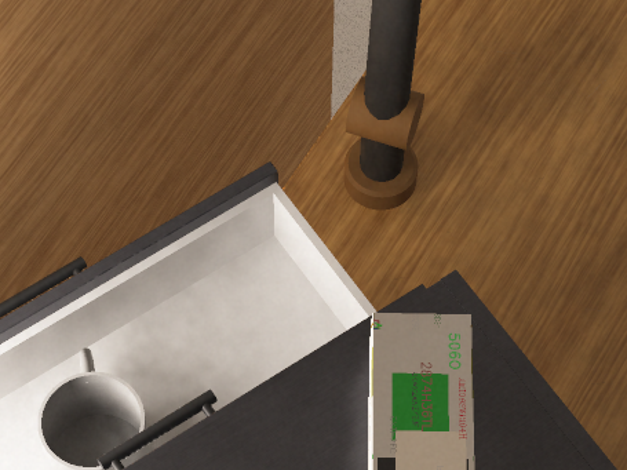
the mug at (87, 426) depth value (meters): 1.71
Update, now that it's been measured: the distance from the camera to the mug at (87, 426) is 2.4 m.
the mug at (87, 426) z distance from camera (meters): 2.4
